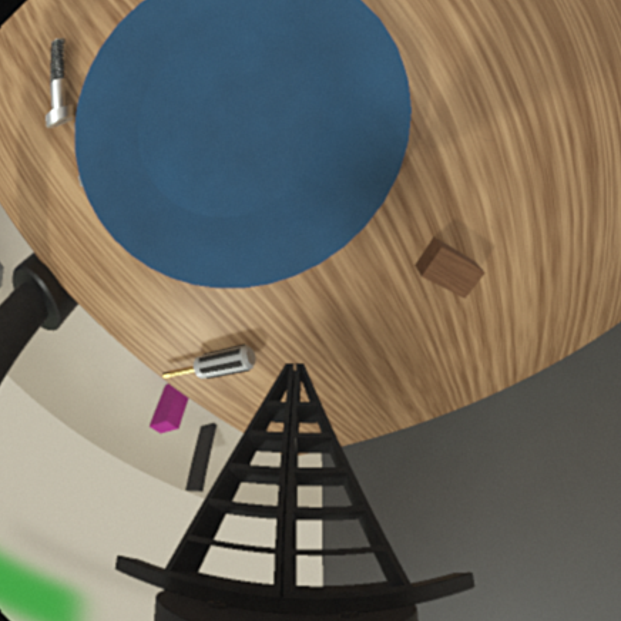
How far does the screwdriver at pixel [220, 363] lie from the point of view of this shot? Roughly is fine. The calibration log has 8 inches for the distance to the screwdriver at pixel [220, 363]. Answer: 8 inches
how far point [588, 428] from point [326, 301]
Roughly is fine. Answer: about 16 inches
